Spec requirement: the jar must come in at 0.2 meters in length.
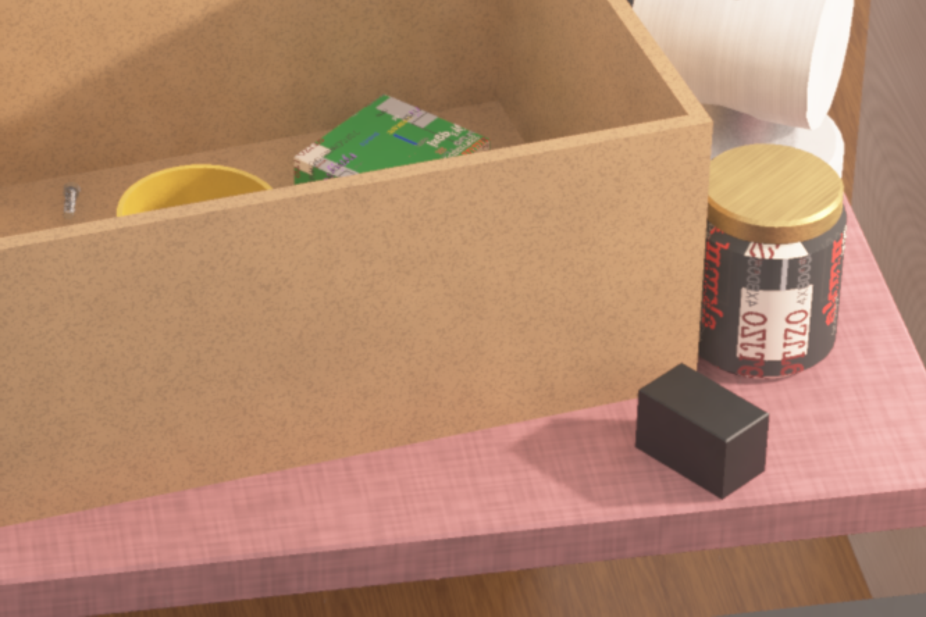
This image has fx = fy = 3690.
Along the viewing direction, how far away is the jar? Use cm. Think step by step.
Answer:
Physical size: about 12.6 cm
Opposite edges: (766, 379), (781, 144)
Size in pixels = sqrt((781 - 766)^2 + (379 - 144)^2) = 235 px
Depth = focal length * physical size / size in pixels = 3690 * 12.6 / 235 = 197.8 cm
